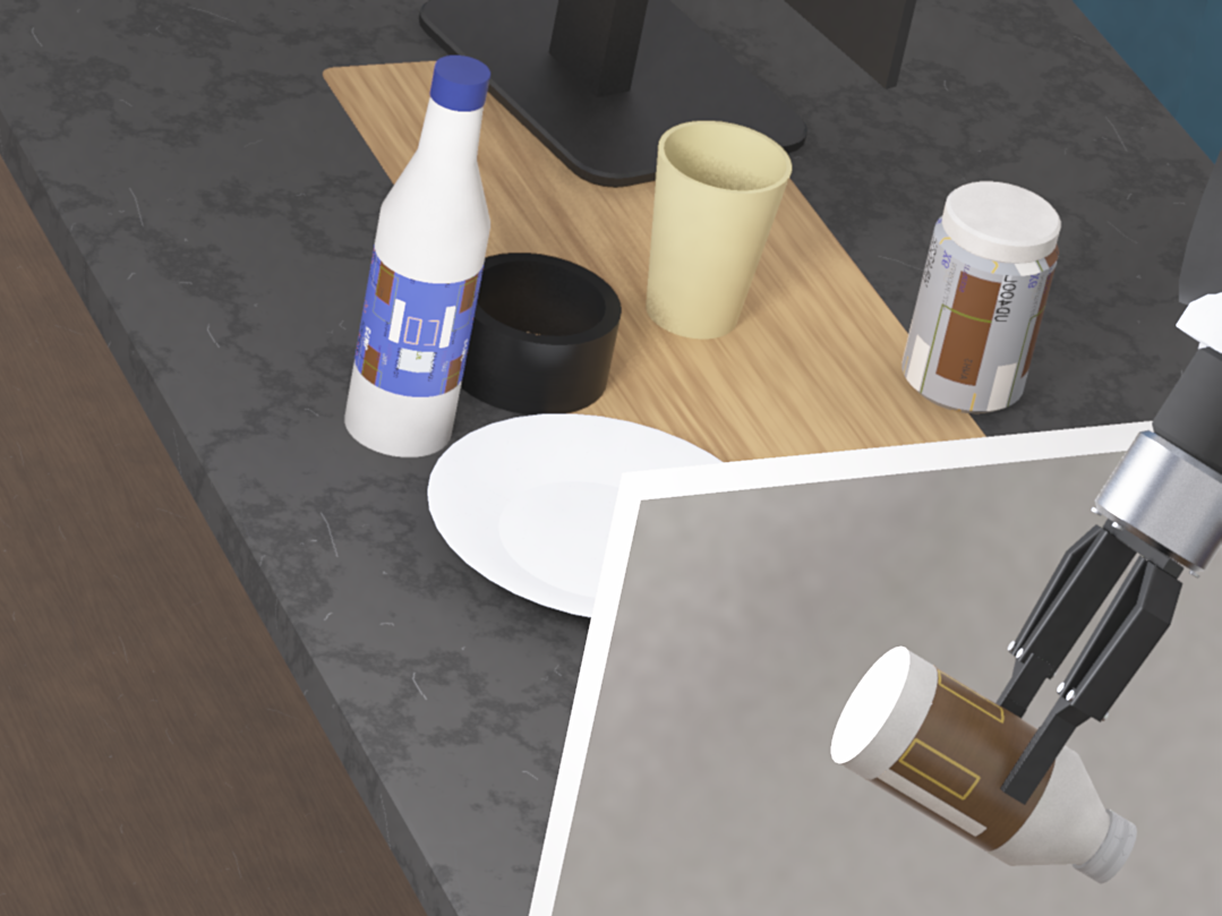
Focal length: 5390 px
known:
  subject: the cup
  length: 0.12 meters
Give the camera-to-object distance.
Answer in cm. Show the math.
True span = 12.0 cm (from the question)
Edge pixels: (710, 338), (727, 123)
Span in pixels = √((727 − 710)² + (338 − 123)²) = 216 px
Depth = focal length × true span / span in pixels = 5390 × 12.0 / 216 = 299.4 cm
